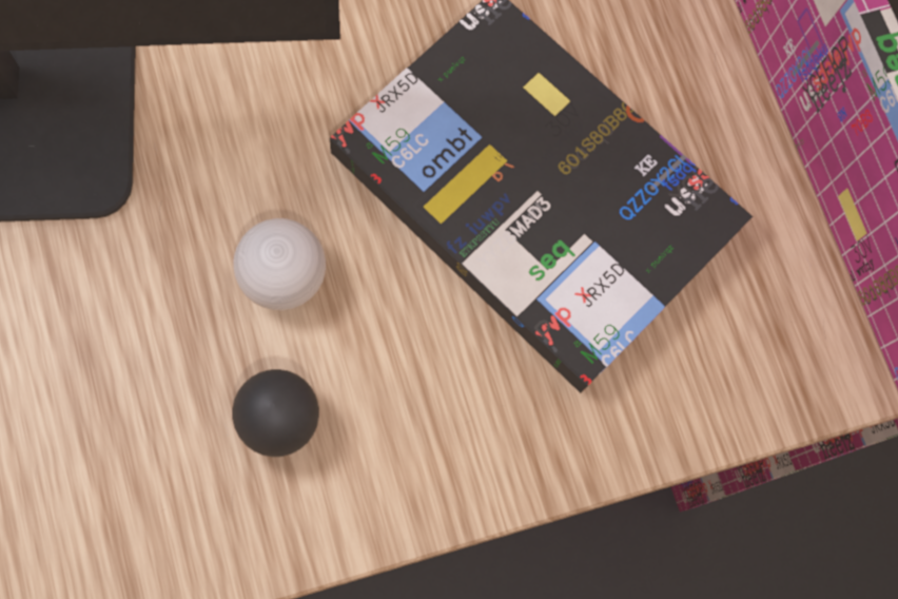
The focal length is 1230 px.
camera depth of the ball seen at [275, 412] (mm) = 767
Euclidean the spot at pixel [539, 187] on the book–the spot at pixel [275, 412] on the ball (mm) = 239
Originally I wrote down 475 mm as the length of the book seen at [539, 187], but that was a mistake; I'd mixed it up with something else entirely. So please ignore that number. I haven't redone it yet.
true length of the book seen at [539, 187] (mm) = 243
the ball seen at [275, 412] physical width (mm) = 55
